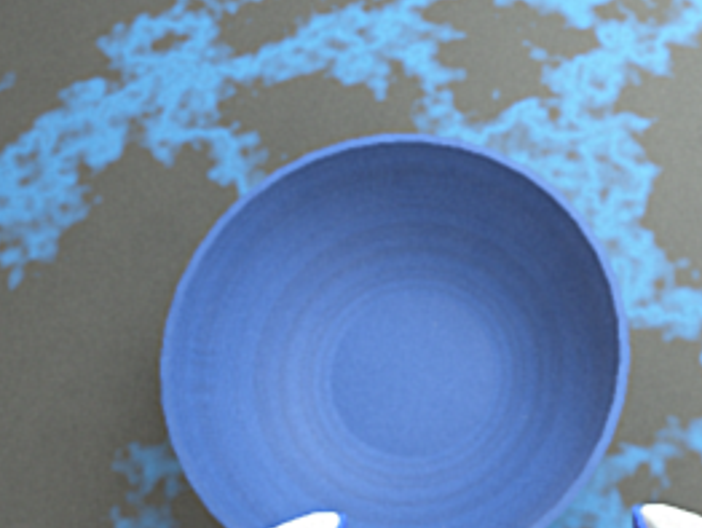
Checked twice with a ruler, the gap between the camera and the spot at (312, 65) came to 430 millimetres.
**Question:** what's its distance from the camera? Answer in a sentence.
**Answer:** The depth is 430 millimetres.

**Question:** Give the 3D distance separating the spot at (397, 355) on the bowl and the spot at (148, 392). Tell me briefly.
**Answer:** Straight line: 103 millimetres.

